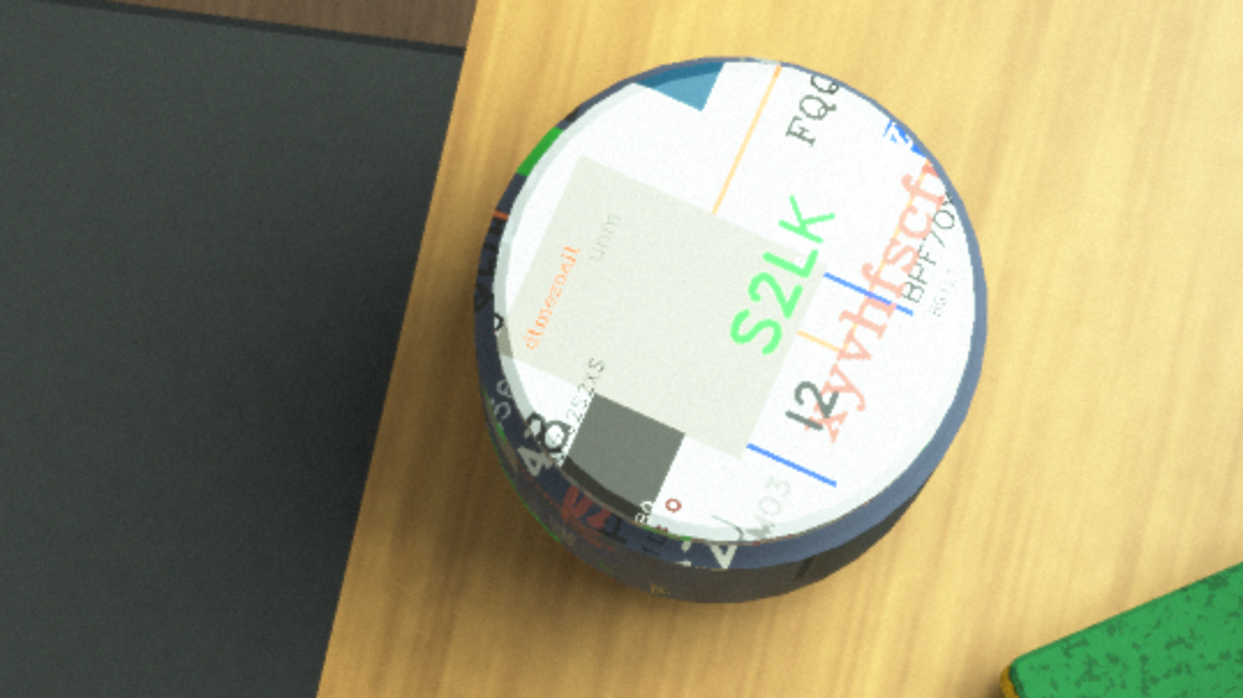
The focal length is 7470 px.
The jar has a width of 8.2 centimeters.
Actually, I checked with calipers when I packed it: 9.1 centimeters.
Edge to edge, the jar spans 9.1 centimeters.
